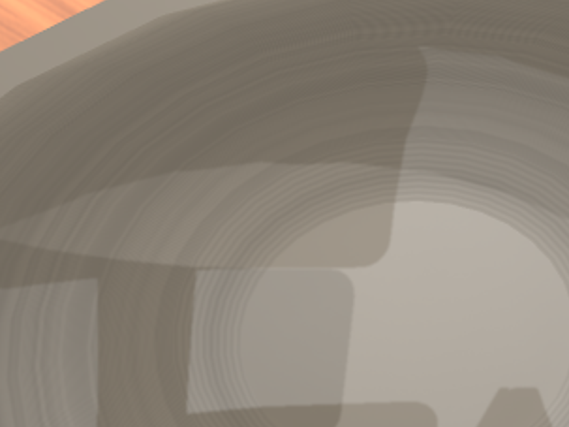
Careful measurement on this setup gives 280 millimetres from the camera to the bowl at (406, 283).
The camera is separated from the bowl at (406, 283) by 280 millimetres.
